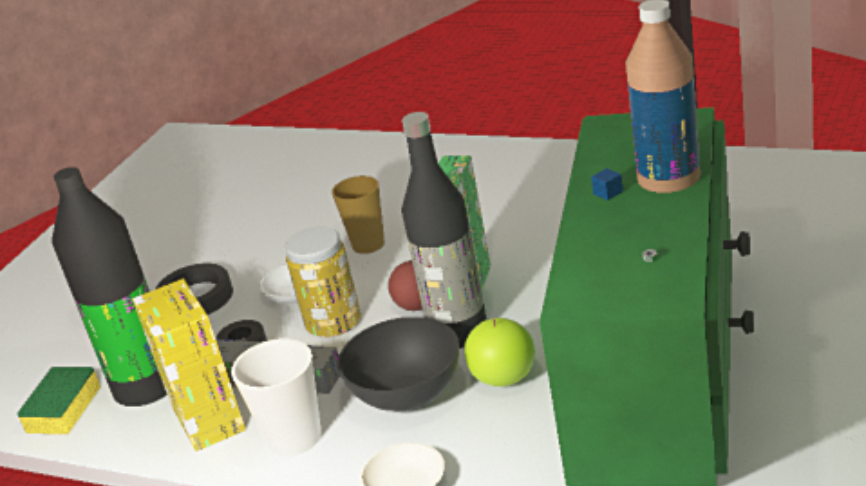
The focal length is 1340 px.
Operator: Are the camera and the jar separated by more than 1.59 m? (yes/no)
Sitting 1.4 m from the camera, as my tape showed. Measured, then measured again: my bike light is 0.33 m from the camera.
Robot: no
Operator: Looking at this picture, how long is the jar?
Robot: roughly 0.12 m
